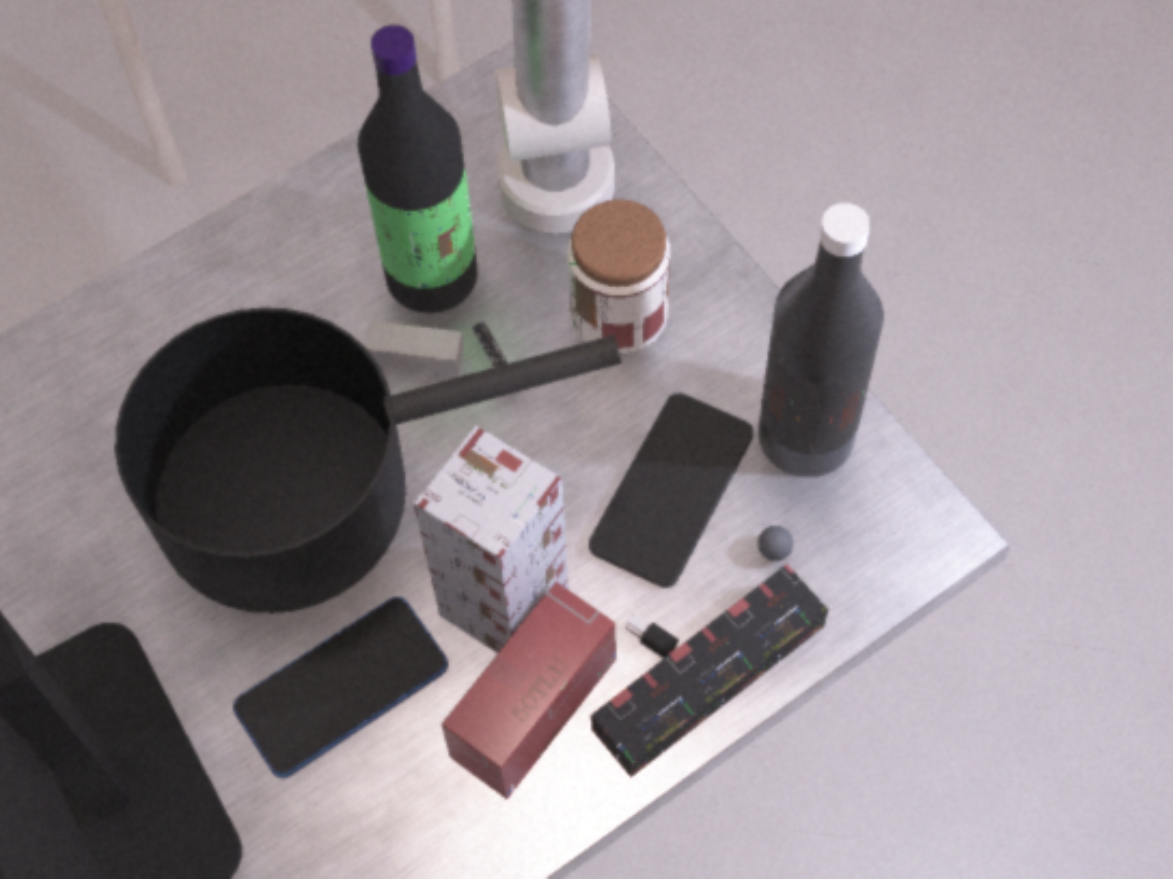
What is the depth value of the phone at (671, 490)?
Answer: 1.46m
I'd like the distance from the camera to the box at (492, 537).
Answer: 1.23m
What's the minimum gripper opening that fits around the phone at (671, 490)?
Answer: 0.07m
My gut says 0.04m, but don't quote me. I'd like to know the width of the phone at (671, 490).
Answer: 0.07m
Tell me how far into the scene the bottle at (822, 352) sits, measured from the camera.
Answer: 1.3m
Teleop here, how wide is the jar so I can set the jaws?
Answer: 0.07m
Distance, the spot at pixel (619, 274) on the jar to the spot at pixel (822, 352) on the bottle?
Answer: 0.19m
